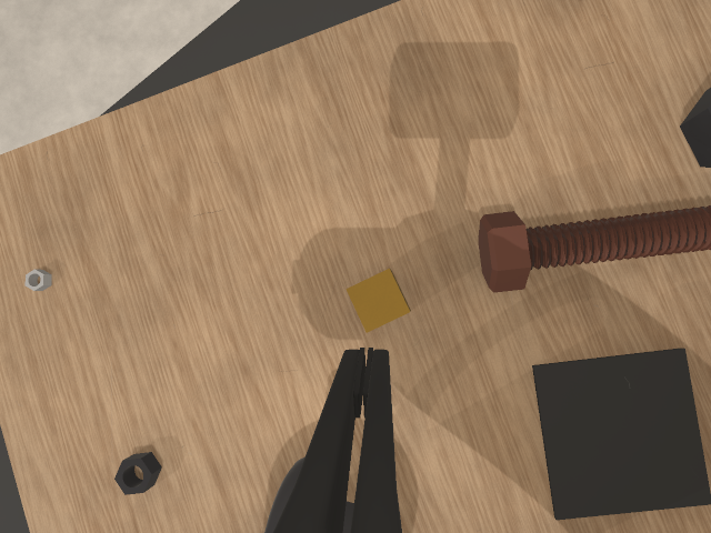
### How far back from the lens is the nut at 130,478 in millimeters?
216 mm.

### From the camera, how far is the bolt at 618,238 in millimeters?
171 mm.

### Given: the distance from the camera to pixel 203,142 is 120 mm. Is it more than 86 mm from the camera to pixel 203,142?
Yes.

